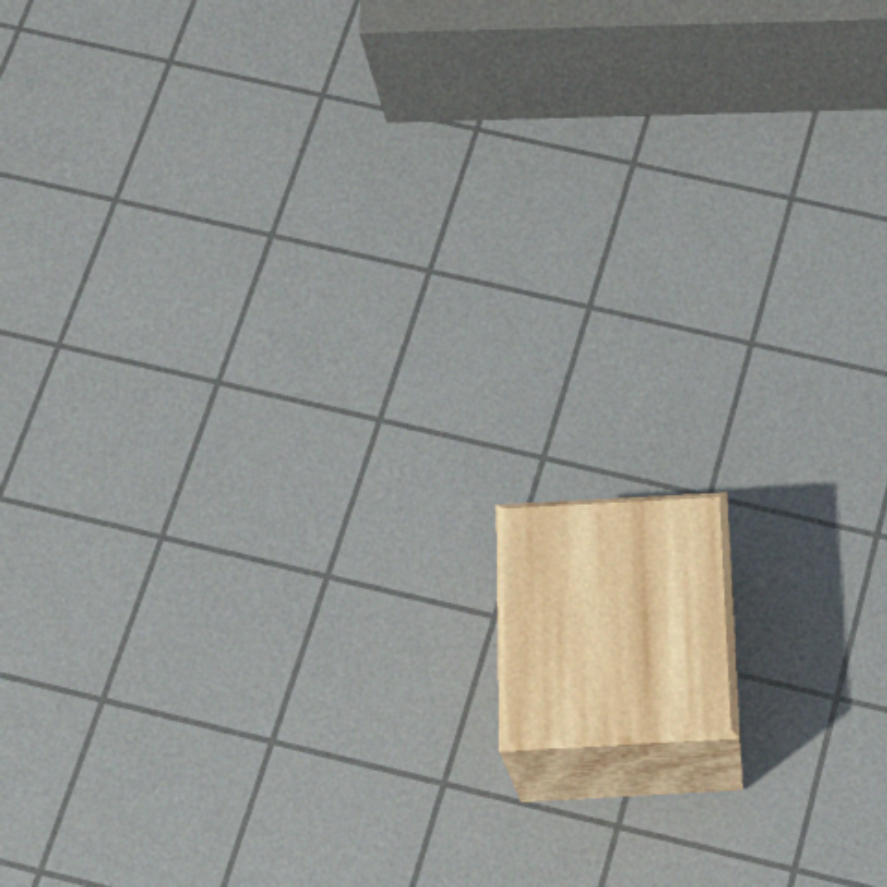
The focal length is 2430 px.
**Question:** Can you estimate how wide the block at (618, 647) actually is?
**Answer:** 3.3 cm

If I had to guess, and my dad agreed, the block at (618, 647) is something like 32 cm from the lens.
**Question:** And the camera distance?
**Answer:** 34 cm

